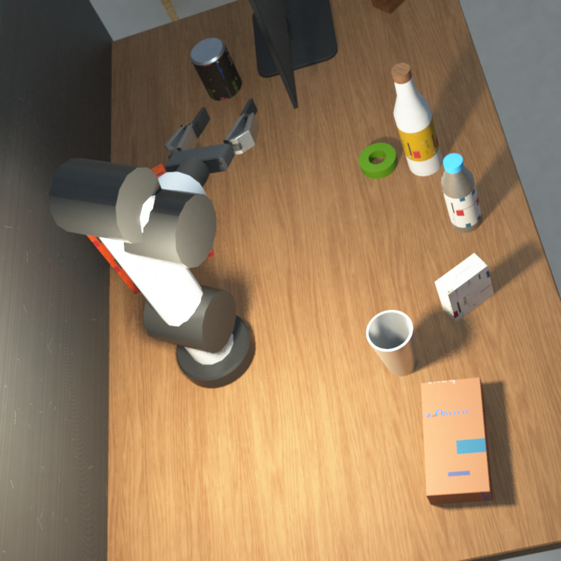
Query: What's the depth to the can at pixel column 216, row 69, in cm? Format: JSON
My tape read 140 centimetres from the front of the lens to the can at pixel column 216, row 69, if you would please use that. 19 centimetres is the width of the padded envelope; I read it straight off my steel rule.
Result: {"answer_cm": 140}
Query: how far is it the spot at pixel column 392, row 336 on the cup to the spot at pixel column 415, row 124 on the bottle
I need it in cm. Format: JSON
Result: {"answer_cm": 27.9}
